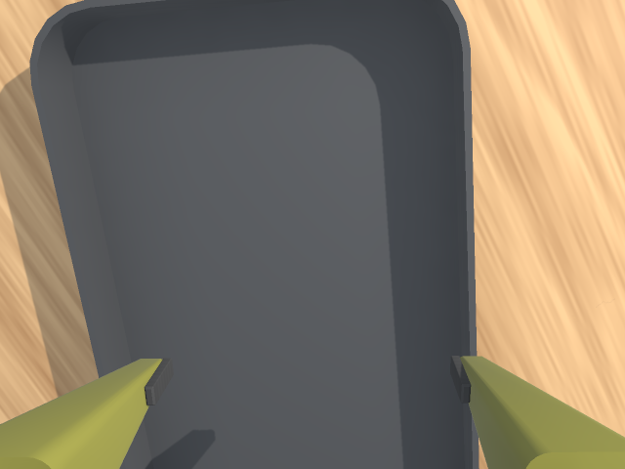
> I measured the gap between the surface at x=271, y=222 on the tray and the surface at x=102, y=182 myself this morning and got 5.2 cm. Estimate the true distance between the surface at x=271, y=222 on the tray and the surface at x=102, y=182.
5.2 cm
